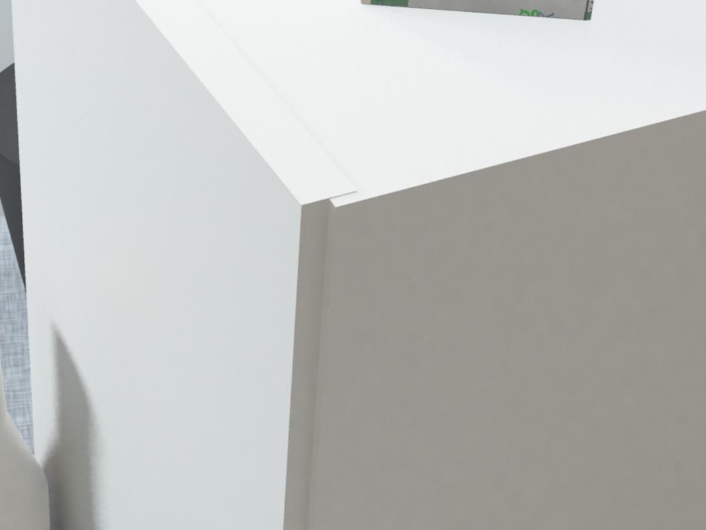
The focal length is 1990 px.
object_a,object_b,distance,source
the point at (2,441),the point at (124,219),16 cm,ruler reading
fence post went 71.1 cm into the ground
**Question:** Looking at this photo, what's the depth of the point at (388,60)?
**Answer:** approx. 55.2 cm

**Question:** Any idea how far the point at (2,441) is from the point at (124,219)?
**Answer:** 16 cm

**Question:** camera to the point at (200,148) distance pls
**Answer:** approx. 55 cm

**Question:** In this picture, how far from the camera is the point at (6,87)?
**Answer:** approx. 103.7 cm

